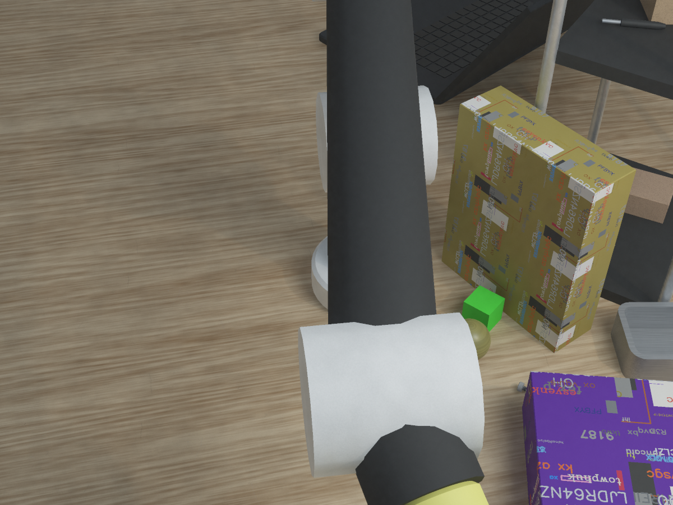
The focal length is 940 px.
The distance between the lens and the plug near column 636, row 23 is 89 cm.
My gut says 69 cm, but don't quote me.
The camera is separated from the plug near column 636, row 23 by 89 cm.
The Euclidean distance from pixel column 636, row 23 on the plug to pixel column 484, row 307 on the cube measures 31 cm.
